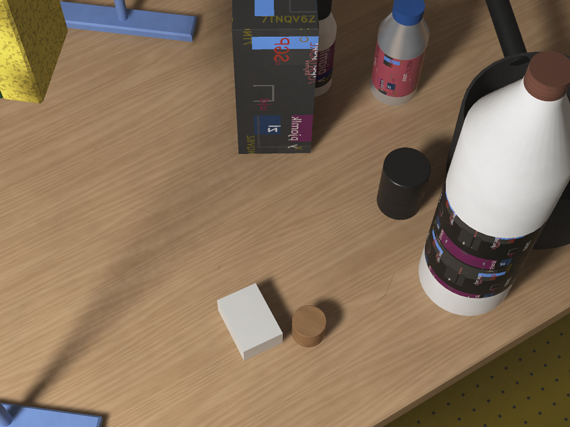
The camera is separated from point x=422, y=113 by 96.4cm.
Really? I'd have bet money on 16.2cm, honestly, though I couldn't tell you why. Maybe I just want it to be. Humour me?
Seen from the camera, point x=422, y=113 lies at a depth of 96.4cm.
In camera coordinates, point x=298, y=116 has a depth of 88cm.
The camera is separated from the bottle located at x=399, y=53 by 89.5cm.
